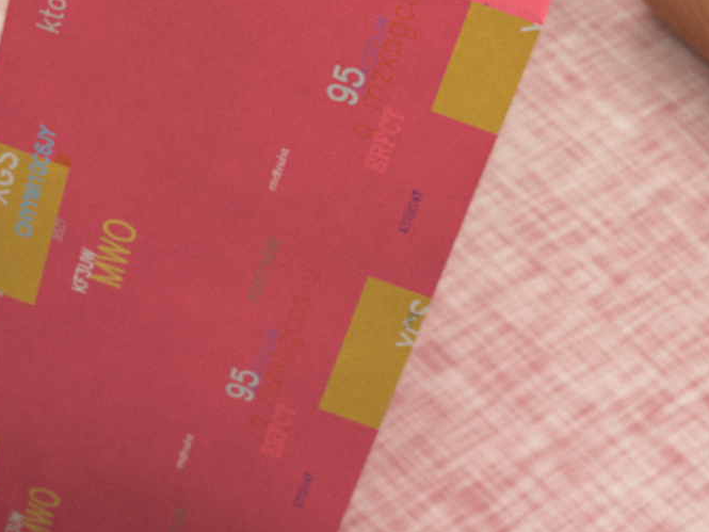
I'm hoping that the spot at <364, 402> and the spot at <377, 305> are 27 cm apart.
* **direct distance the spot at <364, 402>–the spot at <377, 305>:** 2 cm
